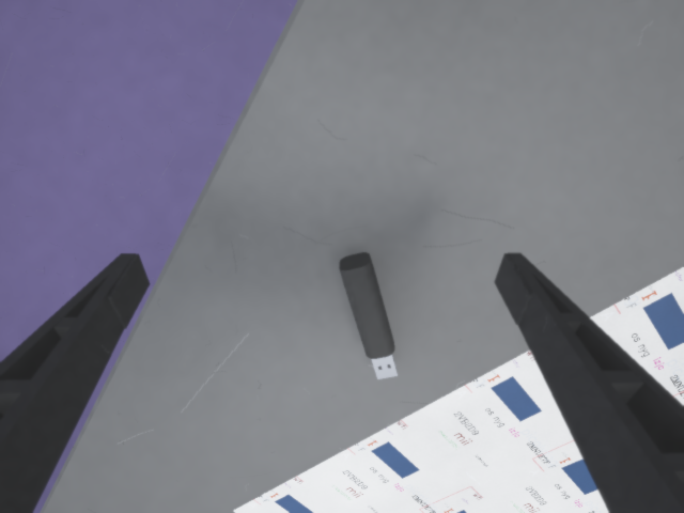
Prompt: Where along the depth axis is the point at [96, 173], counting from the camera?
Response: 29.8 inches.

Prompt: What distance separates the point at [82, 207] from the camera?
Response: 31.1 inches.

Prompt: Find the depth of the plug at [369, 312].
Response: 5.3 inches.

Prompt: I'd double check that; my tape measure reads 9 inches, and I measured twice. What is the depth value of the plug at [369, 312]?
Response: 9 inches.

